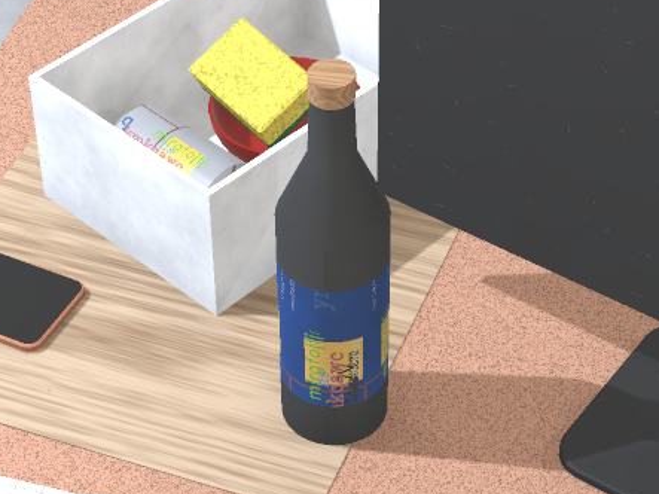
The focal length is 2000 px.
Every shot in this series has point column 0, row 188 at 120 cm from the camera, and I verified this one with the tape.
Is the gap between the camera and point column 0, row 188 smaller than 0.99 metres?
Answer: no
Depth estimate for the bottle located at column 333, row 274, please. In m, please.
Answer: 0.96 metres
